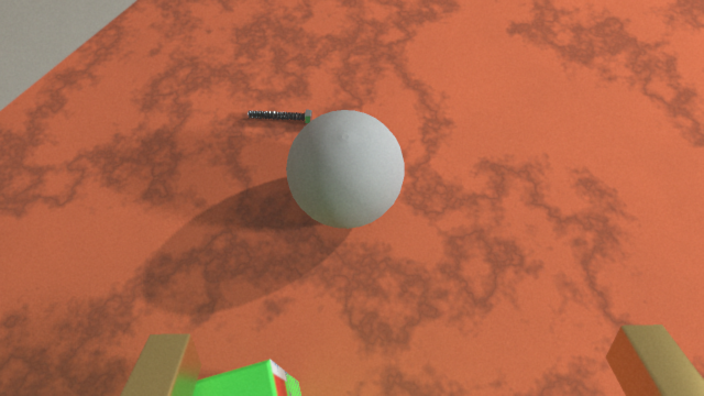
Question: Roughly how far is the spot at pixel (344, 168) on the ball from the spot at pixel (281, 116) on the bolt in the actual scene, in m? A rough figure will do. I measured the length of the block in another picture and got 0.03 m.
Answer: approx. 0.07 m

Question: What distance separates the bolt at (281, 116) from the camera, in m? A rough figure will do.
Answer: approx. 0.21 m

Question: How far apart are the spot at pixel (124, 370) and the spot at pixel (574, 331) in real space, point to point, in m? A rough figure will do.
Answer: approx. 0.17 m

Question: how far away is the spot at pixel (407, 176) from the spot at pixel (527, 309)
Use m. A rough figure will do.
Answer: approx. 0.07 m

